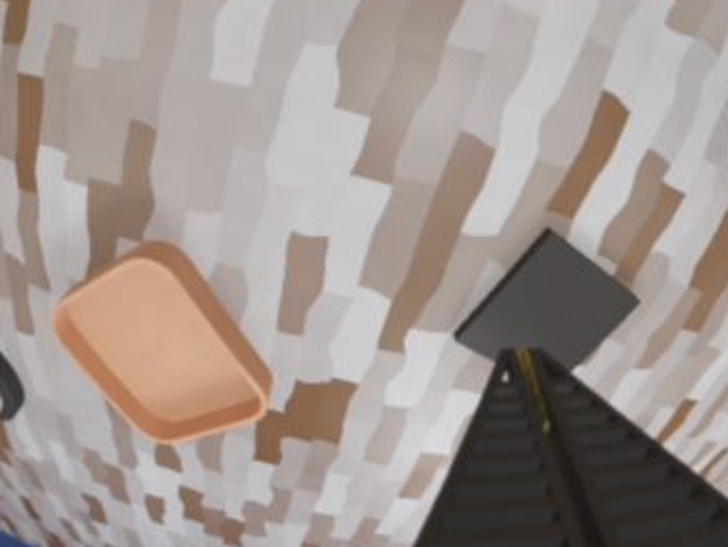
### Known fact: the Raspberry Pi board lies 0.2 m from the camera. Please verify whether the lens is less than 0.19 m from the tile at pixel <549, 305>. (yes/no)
no

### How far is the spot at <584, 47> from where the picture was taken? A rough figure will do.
approx. 0.18 m

